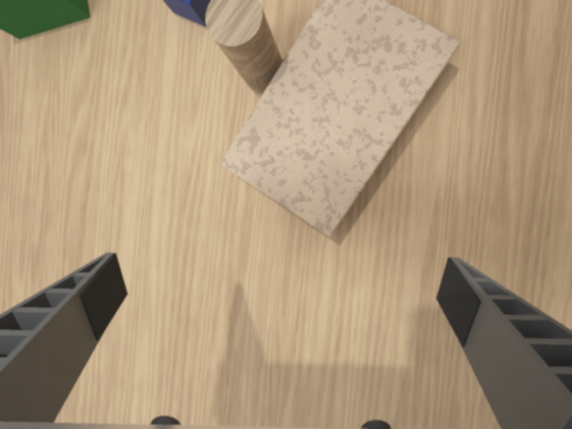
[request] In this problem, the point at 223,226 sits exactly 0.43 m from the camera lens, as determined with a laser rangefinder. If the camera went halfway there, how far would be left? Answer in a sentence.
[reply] That comes to 0.215 m.
